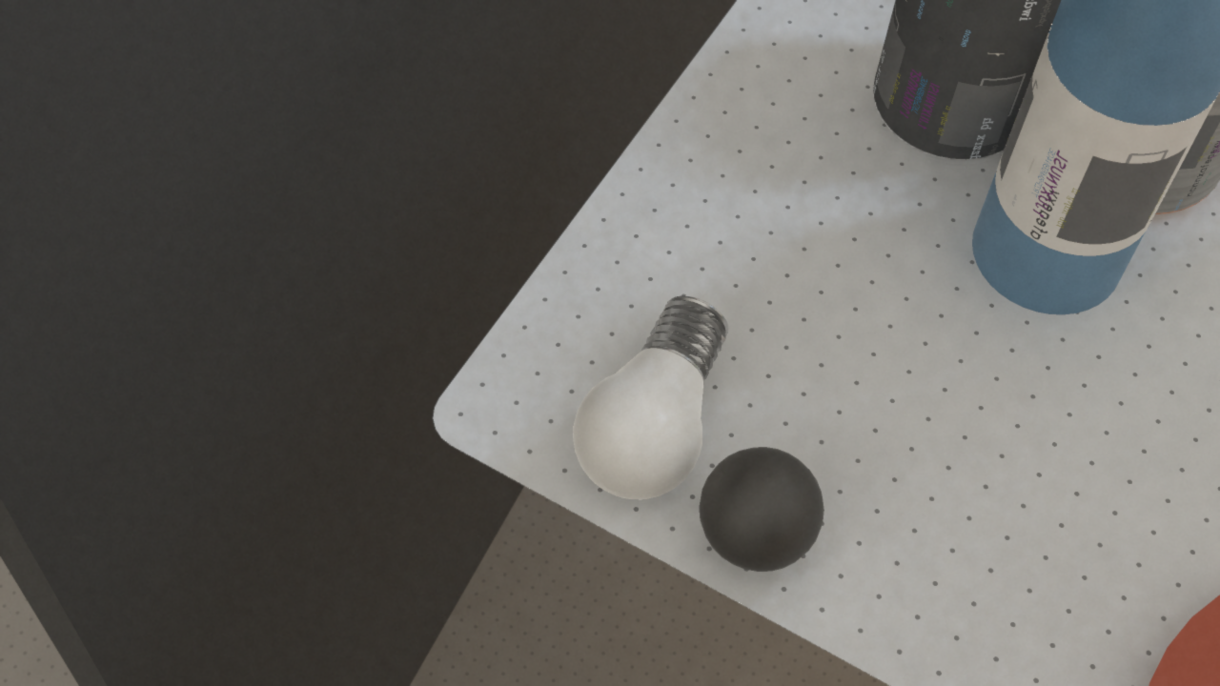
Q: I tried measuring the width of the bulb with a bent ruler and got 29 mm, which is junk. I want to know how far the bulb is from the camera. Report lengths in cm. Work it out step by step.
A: Physical size ≈ 3.7 cm
Edge pixels: (622, 366), (702, 436)
Size in the image = √((702 - 622)² + (436 - 366)²) = 106 px
Focal length ≈ 1710 px
Depth = focal length × physical size / size in the image = 1710 × 3.7 / 106 = 59.7 cm
